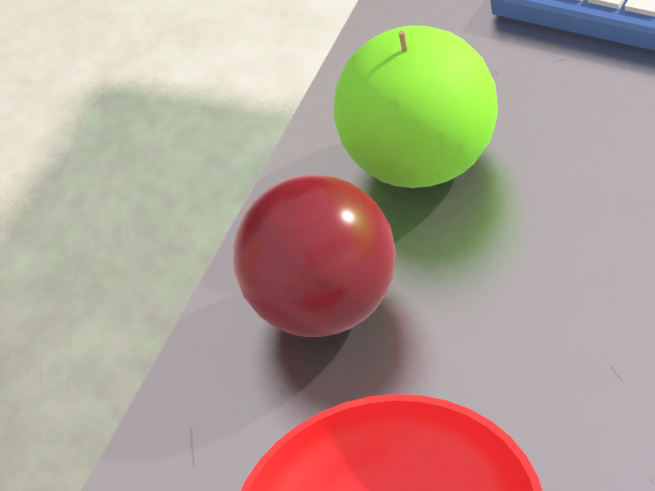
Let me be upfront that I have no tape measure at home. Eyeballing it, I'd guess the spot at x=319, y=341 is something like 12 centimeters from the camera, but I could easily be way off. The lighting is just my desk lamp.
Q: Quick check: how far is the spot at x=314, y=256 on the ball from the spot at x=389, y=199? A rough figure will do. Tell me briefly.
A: Looks like 10 centimeters.
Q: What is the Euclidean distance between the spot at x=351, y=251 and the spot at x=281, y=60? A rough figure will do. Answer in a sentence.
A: The distance is about 122 centimeters.
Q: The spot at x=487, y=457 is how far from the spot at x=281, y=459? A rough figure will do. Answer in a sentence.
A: I get 8 centimeters.
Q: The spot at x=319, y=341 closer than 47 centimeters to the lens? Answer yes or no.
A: no
